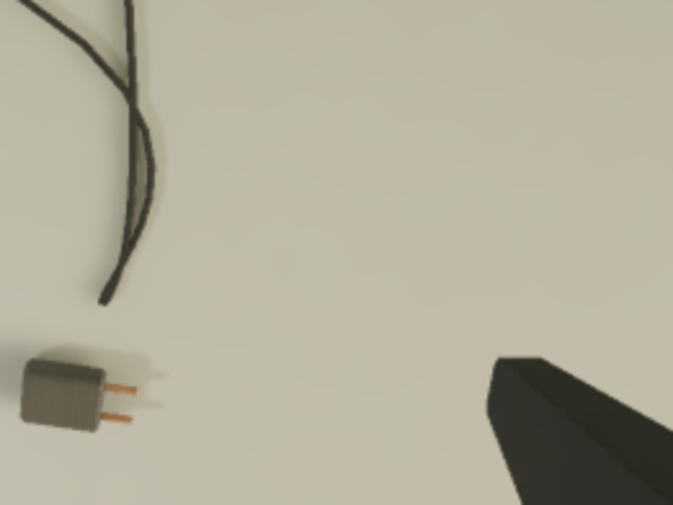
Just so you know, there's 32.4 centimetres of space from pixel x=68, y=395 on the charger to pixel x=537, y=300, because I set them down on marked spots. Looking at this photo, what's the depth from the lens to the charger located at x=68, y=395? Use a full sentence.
The z-distance from the camera to the charger located at x=68, y=395 is 58.8 centimetres.
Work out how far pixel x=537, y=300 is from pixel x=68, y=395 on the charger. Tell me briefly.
Straight-line distance, pixel x=68, y=395 on the charger to pixel x=537, y=300: 32.4 centimetres.
